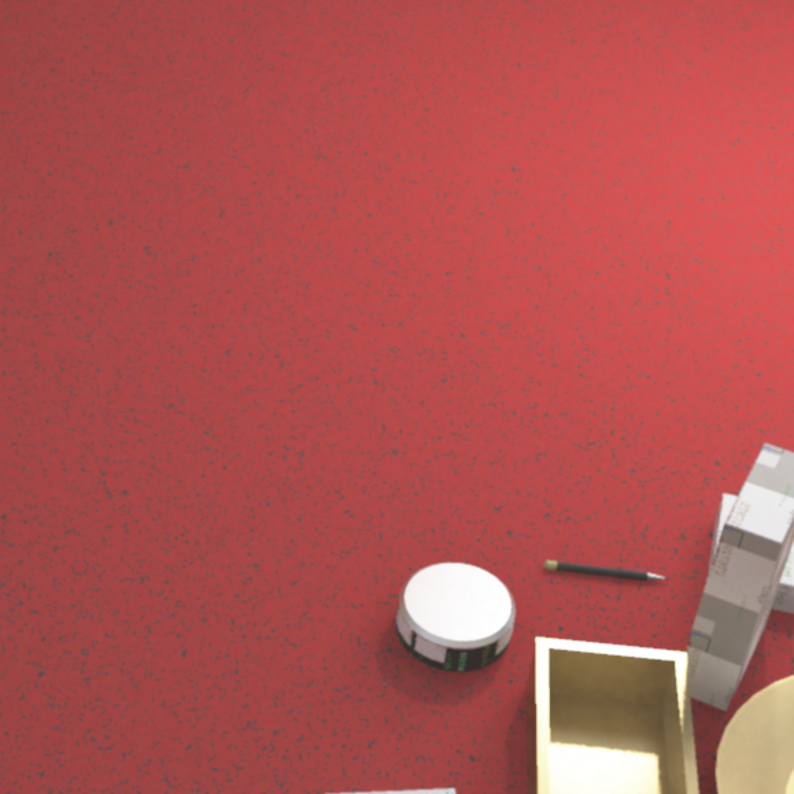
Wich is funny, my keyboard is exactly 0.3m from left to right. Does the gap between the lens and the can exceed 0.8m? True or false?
true

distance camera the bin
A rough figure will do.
1.3m

